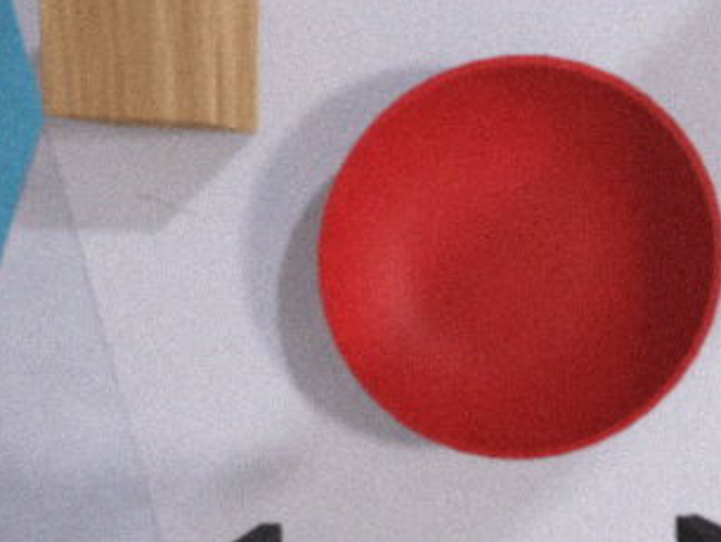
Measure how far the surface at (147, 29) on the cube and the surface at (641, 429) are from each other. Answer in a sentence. I get 20 centimeters.
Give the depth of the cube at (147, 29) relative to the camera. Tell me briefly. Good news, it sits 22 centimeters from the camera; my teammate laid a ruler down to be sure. 22 centimeters, as you mentioned.
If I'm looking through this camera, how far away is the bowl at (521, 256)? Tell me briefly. 25.8 centimeters from the camera.
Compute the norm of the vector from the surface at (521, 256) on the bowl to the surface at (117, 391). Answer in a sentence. I get 15.1 centimeters.
